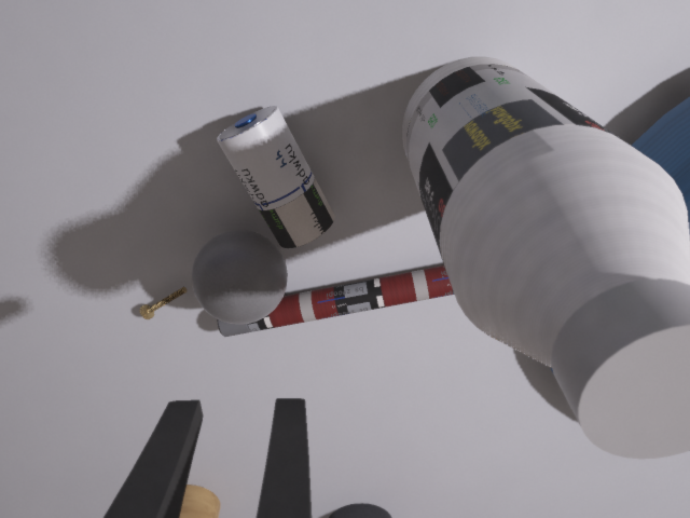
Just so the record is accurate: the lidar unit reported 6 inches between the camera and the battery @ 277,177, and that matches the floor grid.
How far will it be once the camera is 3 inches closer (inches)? 3 inches
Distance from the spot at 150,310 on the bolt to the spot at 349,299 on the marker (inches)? Approximately 3 inches
